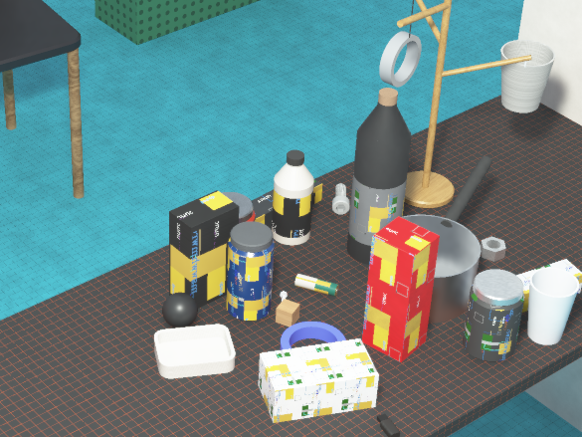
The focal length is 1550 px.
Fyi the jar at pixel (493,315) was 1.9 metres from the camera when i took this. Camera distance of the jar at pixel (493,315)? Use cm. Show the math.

Depth = 190.0 cm (your figure)
No estimate is needed, so the answer is 190.0 cm.
